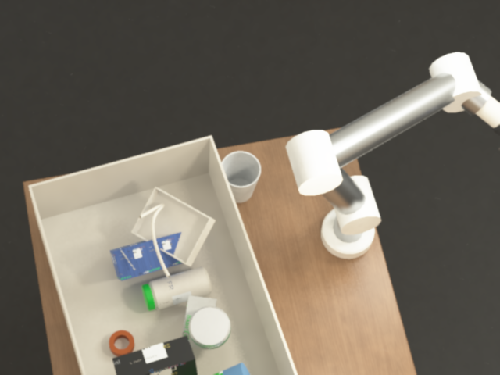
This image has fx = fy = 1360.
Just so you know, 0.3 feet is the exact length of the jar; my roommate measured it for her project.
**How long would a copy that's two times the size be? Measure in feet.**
0.6 feet

